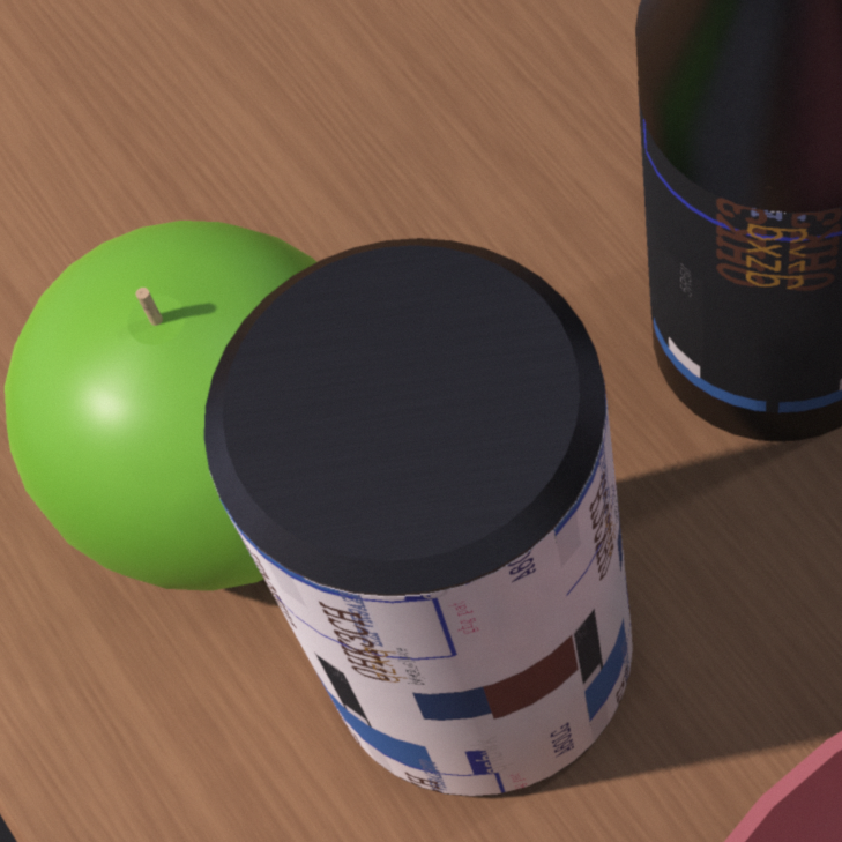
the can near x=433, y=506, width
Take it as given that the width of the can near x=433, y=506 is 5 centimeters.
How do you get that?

Actual size: about 5.0 cm (given)
No estimate is needed, so the answer is 5.0 cm.
